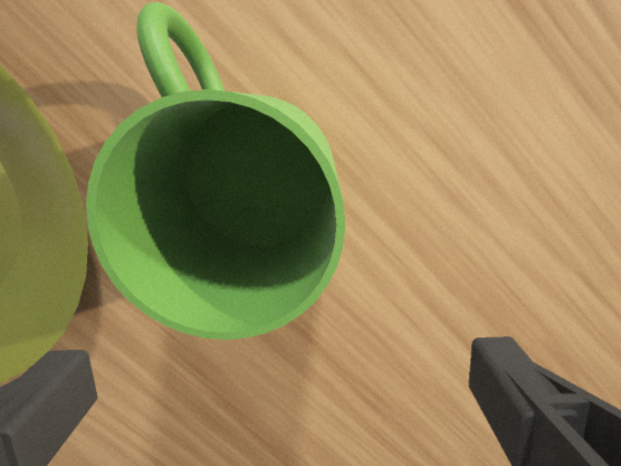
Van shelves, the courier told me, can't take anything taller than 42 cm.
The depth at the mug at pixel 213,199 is 25 cm.
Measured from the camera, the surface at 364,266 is 26 cm away.
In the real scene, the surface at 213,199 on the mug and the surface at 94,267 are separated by 9 cm, point to point.
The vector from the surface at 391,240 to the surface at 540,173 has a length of 9 cm.
